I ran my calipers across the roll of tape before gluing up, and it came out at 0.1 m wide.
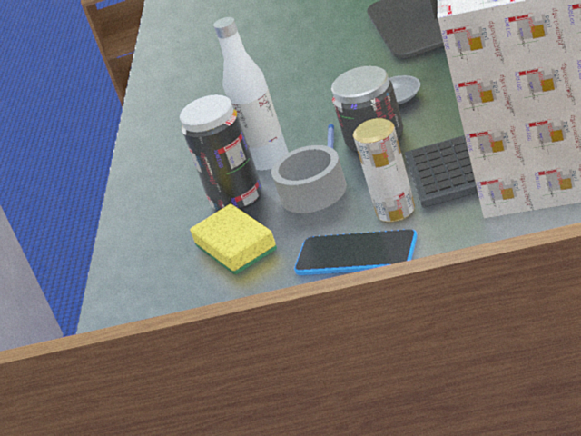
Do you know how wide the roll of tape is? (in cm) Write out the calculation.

Actual size ≈ 10.0 cm (from the question)
So the width is 10.0 cm.
